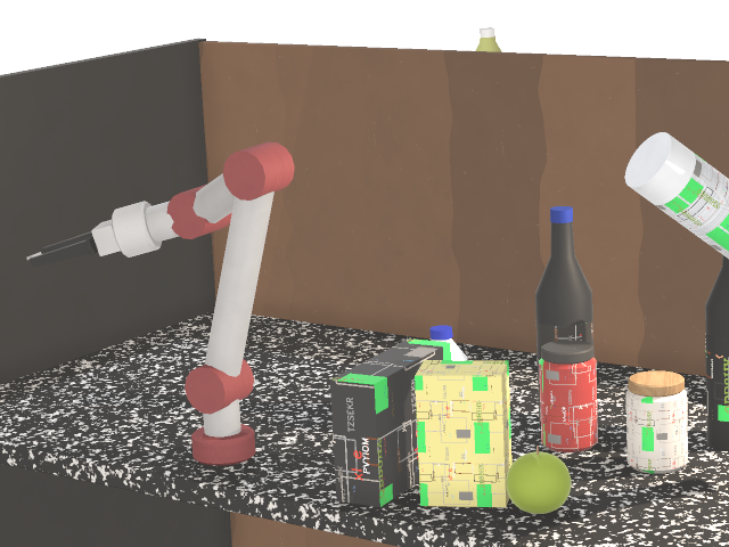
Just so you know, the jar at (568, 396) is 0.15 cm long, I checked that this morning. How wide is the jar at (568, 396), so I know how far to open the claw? 0.07 m.
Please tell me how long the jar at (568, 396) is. I think there's been a mix-up: it looks like 0.15 m, not 0.15 cm.
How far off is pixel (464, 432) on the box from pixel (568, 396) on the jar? 0.24 m.
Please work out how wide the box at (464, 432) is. 0.11 m.
